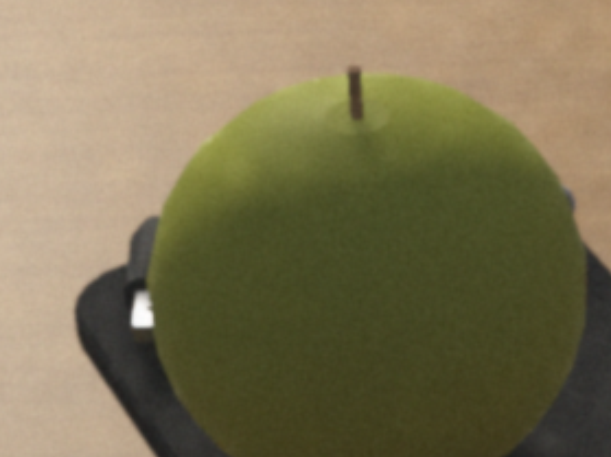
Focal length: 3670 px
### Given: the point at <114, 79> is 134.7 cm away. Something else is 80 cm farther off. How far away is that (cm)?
214.7 cm.

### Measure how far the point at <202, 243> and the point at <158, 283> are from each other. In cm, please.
1.9 cm.

